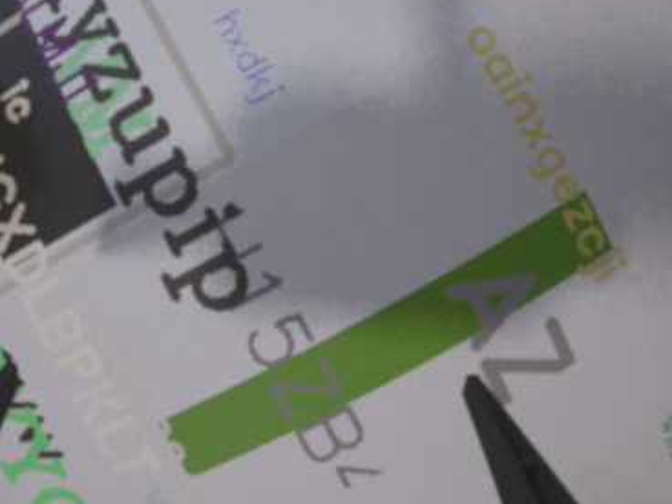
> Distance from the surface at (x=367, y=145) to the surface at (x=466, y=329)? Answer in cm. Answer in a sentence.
From the surface at (x=466, y=329) to the surface at (x=367, y=145) it is 5.9 centimetres.
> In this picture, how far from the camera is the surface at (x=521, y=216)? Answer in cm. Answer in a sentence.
The camera sees the surface at (x=521, y=216) at a depth of 17.3 centimetres.
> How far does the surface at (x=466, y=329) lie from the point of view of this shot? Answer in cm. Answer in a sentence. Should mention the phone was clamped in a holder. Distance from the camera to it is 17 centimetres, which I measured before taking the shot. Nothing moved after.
The surface at (x=466, y=329) sits 17 centimetres from the camera.
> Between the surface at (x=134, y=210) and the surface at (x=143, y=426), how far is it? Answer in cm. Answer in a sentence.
Between the surface at (x=143, y=426) and the surface at (x=134, y=210), the distance is 6.2 centimetres.
